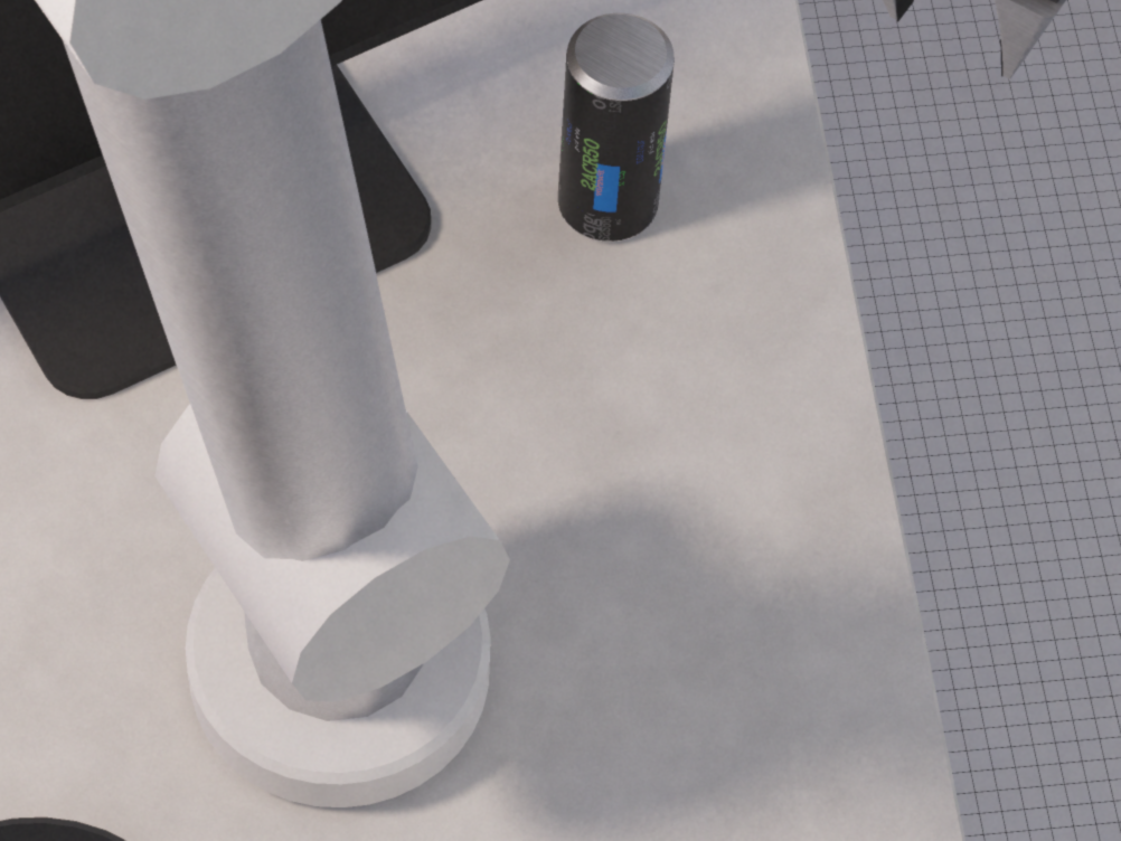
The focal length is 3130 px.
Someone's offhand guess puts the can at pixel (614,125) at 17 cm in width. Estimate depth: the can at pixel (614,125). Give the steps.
Actual size ≈ 5.2 cm
Edge pixels: (562, 124), (666, 131)
Size in the image = √((666 - 562)² + (131 - 124)²) = 104 px
Depth = focal length × actual size / size in the image = 3130 × 5.2 / 104 = 156.5 cm
